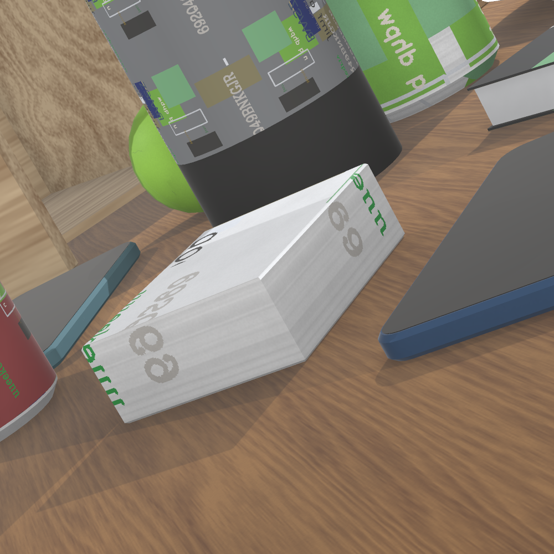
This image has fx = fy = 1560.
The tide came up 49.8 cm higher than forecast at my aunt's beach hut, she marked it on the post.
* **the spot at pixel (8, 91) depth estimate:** 111.8 cm
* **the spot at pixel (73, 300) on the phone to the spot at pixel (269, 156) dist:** 11.8 cm
